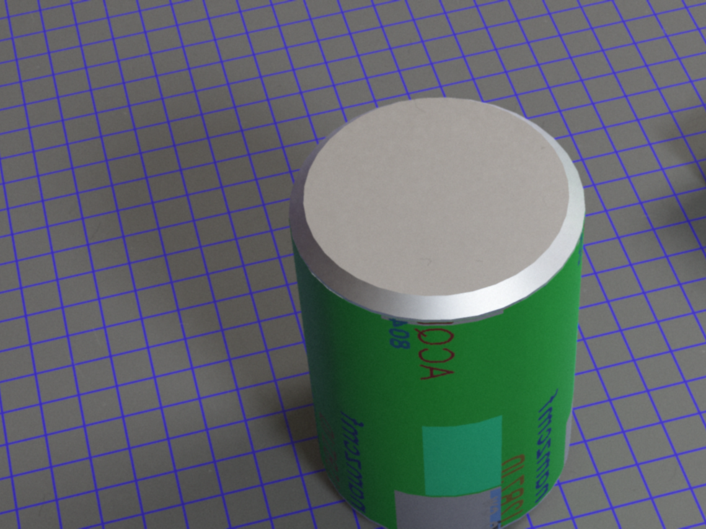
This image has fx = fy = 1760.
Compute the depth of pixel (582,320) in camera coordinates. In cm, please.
Its depth is about 54.8 cm.
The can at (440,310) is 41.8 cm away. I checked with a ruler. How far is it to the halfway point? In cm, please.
Going by the figure you gave, it's 20.9 cm.
